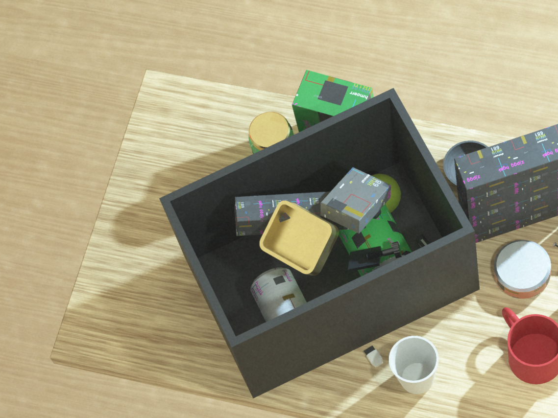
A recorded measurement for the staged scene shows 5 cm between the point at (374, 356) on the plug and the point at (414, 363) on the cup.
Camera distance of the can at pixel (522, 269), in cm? 236
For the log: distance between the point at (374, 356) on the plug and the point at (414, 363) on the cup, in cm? 5
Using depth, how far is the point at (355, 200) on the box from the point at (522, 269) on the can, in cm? 24
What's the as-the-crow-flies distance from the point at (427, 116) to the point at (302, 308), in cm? 100
